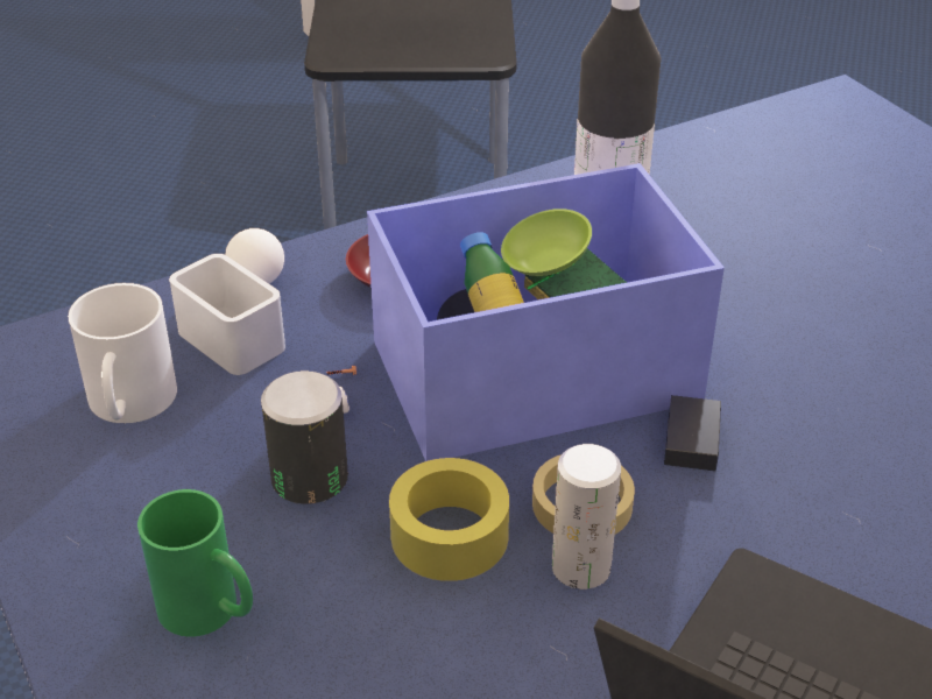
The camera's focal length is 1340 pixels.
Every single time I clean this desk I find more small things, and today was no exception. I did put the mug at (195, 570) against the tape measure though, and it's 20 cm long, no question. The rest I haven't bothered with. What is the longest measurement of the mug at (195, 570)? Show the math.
Actual size ≈ 20.0 cm, as given
So the length is 20.0 cm.
